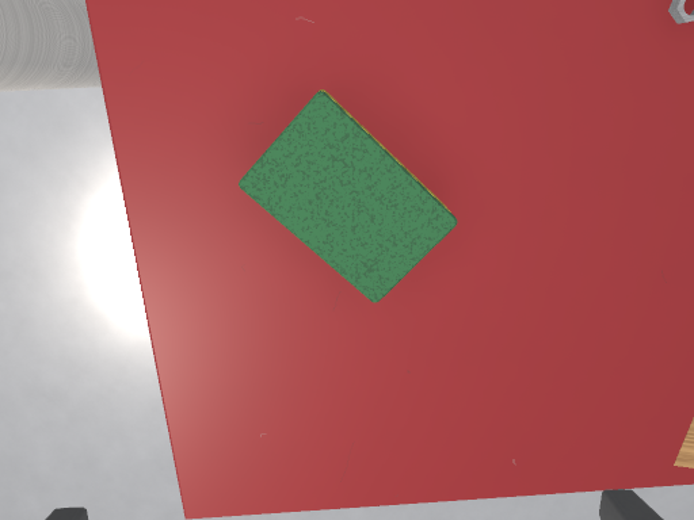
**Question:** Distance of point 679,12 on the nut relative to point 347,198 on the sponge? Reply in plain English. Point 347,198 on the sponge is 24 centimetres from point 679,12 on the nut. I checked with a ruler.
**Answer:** Using the given value, 24 centimetres.

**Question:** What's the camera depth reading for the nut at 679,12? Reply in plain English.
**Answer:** It's 35.1 centimetres away.

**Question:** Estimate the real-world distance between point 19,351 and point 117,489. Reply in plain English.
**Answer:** I get 40.4 centimetres.

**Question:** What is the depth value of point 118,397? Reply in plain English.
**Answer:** The depth is 125.3 centimetres.

